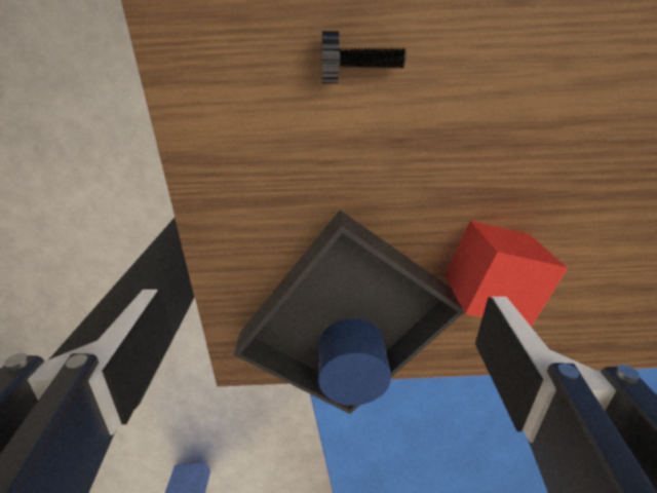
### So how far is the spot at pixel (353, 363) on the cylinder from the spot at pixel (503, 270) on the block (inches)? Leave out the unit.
5.3

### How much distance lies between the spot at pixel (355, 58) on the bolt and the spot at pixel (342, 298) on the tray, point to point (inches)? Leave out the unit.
7.4

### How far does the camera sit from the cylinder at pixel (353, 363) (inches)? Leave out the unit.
11.9

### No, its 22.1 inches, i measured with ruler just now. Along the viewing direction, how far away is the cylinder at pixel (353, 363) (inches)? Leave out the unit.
22.1

